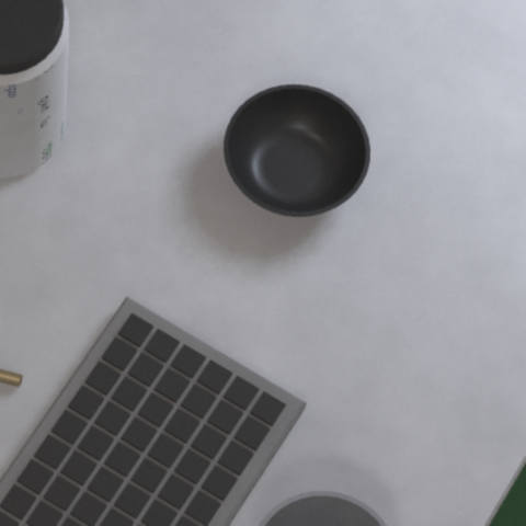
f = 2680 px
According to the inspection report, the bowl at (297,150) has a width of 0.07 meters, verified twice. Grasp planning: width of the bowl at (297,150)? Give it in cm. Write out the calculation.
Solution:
Physical span = 7.0 cm (as stated)
No estimate is needed, so the answer is 7.0 cm.
